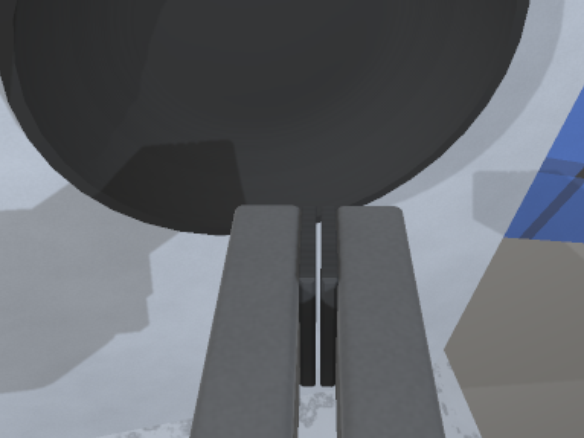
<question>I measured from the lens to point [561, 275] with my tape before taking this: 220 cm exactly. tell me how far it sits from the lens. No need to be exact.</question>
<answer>220 cm</answer>
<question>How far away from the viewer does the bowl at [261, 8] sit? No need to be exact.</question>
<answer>13 cm</answer>
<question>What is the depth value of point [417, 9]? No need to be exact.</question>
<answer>14 cm</answer>
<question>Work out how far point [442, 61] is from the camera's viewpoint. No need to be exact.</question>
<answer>15 cm</answer>
